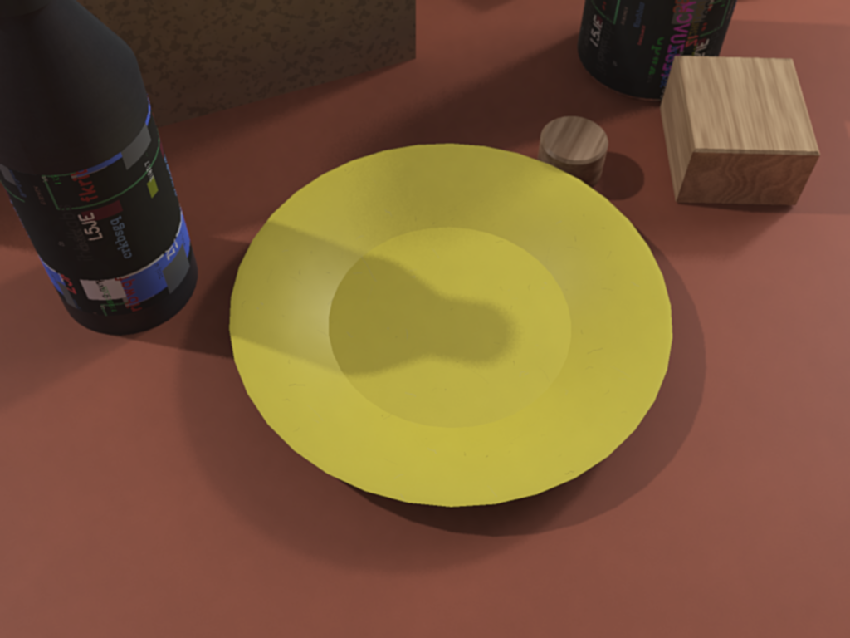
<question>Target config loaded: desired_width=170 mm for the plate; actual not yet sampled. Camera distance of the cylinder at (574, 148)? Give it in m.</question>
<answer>0.451 m.</answer>
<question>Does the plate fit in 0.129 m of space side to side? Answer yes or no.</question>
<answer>No.</answer>
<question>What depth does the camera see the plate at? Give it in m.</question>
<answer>0.416 m.</answer>
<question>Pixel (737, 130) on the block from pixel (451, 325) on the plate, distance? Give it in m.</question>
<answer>0.16 m.</answer>
